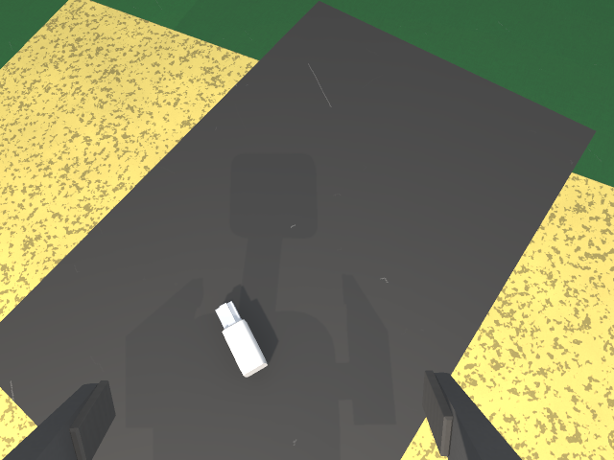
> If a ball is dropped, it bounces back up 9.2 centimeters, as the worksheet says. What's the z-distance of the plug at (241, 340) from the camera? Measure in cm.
About 27 centimeters from the camera.
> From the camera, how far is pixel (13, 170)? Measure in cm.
Roughly 34.8 centimeters.
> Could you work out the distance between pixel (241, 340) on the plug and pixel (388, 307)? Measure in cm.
Around 9.6 centimeters, point to point.
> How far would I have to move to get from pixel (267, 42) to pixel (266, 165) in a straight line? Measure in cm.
They're about 112.8 centimeters apart.
